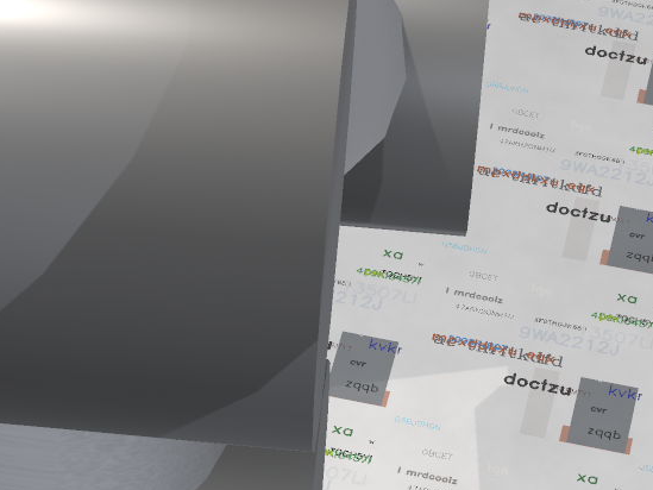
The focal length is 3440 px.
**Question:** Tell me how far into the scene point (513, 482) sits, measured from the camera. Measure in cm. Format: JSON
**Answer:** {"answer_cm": 206.2}

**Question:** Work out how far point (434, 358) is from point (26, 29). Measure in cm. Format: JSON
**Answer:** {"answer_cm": 150.1}

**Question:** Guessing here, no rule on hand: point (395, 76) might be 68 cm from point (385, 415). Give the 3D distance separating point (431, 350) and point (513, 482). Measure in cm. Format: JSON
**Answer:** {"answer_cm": 11.4}

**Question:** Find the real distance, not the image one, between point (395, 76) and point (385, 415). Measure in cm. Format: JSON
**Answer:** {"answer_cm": 119.1}

